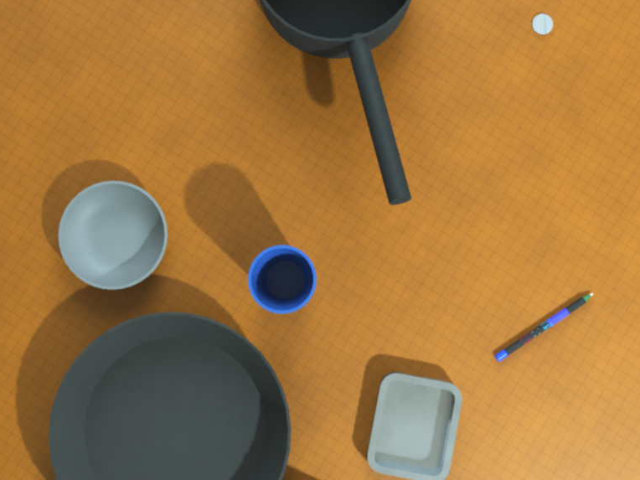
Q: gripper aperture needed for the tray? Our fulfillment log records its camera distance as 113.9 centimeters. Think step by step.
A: Distance from the camera = 113.9 cm (from the question)
Opposite edges: (373, 419), (455, 435)
Size in the image = √((455 - 373)² + (435 - 419)²) = 84 px
Focal length ≈ 1120 px
True size = distance from the camera × size in the image / focal length = 113.9 × 84 / 1120 = 8.5 cm
